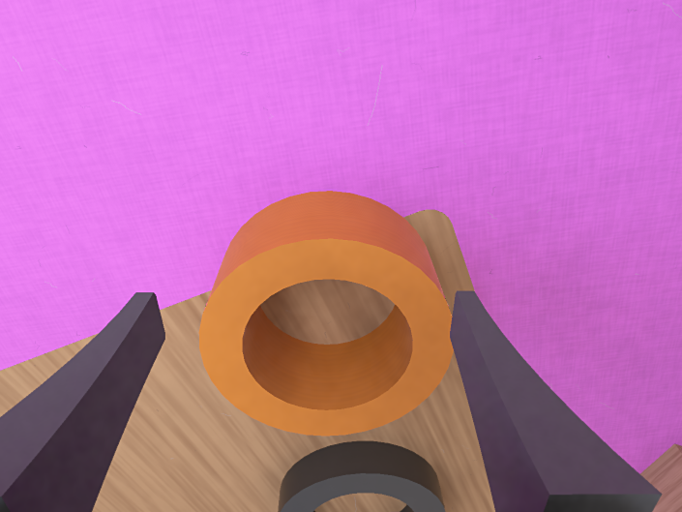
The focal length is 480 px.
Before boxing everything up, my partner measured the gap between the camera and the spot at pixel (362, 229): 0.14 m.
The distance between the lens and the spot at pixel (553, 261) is 0.179 m.
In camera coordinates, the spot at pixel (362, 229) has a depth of 0.14 m.
